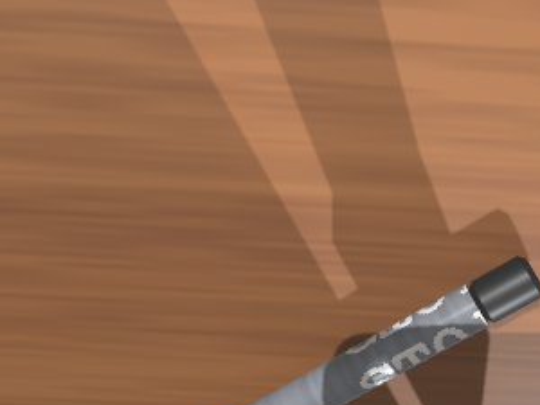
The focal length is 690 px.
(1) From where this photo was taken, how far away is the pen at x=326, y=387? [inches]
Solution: about 4in
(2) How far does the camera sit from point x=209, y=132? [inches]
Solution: about 4in
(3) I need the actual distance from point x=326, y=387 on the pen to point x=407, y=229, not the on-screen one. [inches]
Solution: about 1in
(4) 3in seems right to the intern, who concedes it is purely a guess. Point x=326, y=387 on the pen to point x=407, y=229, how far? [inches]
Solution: about 1in
